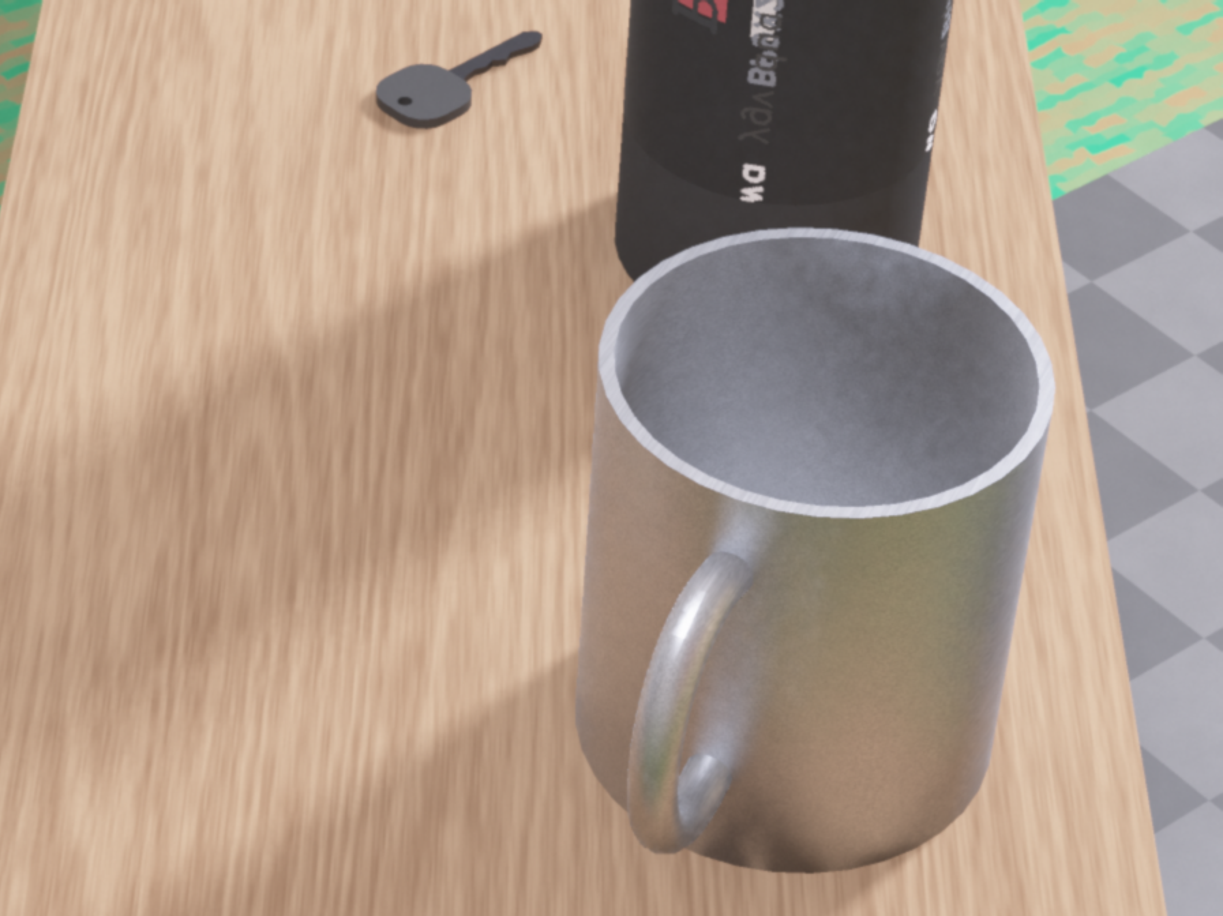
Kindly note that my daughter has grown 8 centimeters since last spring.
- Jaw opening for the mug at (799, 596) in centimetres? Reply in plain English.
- 8.7 centimeters wide.
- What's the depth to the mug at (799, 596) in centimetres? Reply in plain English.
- Looks like 68.6 centimeters.
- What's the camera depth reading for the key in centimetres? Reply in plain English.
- Somewhere near 93.6 centimeters.
